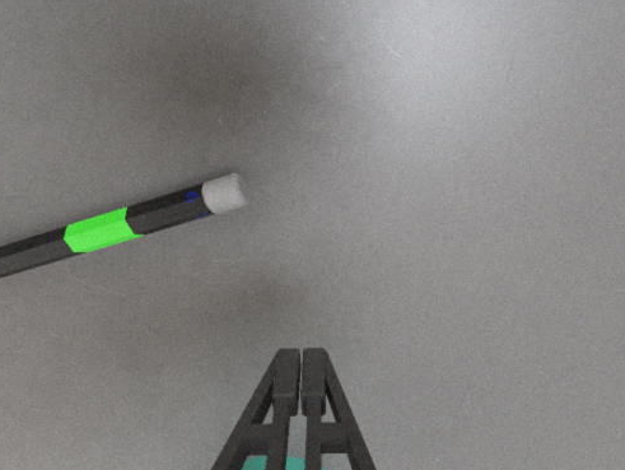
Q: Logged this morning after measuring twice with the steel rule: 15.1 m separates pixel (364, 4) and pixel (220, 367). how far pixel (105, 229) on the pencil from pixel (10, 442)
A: about 16.2 cm
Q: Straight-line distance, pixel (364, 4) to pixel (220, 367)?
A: That 15.1 m doesn't fit this picture. I'd estimate 15.1 cm.
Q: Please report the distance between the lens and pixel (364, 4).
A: about 9.7 cm
